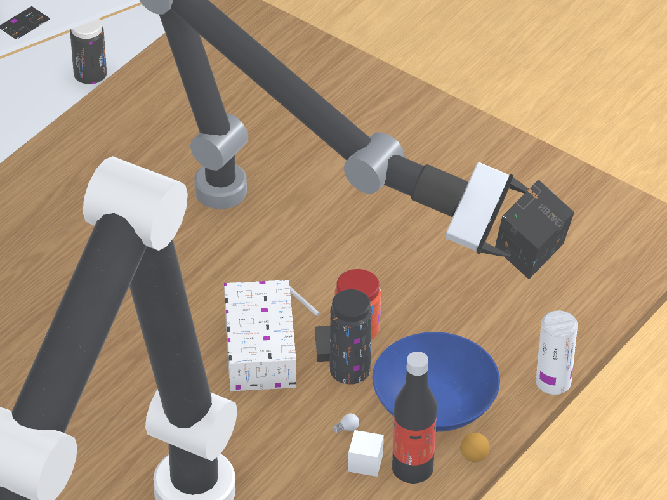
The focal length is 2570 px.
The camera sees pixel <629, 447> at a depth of 4.56m.
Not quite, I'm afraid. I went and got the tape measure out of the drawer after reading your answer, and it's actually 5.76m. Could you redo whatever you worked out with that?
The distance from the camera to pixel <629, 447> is 5.76m.
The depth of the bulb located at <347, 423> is 4.74m.
